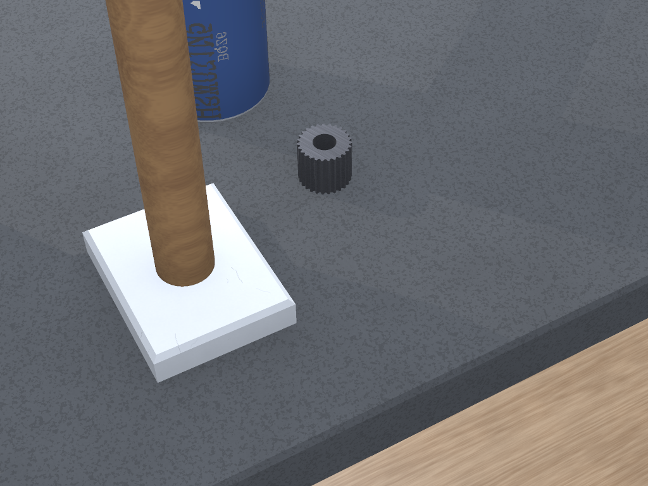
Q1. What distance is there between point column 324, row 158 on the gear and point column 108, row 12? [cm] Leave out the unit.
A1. 14.1

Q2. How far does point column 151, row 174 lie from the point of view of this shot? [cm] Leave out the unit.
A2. 36.3

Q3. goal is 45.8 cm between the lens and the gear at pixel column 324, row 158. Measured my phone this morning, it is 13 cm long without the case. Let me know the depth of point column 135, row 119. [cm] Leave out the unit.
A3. 34.7

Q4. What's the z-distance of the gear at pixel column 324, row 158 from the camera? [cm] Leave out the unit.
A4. 44.3

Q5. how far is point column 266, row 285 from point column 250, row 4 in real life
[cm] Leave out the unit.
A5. 12.1

